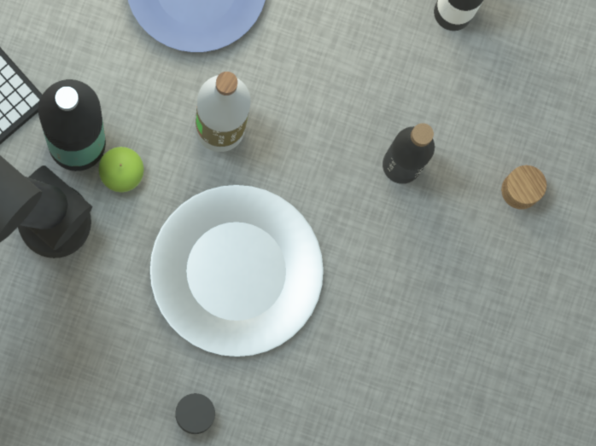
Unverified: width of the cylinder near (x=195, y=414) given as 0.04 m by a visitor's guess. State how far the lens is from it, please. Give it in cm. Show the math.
Real size: about 5.8 cm
Edge pixels: (175, 413), (214, 413)
Size in pixels = 214 - 175 = 39 px
Focal length: about 1890 px
Distance = focal length * real size / size in pixels = 1890 * 5.8 / 39 = 281.1 cm
